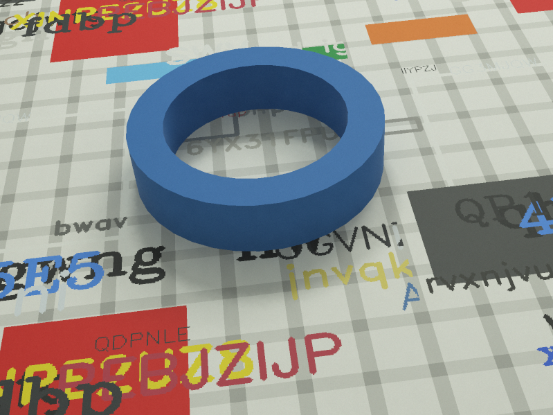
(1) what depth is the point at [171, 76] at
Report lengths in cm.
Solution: About 37 centimeters
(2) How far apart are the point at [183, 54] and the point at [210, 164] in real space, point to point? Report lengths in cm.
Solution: About 8.9 centimeters
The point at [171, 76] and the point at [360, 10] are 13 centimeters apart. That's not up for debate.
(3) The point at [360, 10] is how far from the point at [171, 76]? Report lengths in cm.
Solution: 13 centimeters
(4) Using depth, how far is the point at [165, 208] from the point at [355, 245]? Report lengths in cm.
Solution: About 7.5 centimeters
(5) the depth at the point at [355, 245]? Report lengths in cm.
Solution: About 32.6 centimeters
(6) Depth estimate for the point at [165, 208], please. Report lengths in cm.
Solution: About 32.9 centimeters
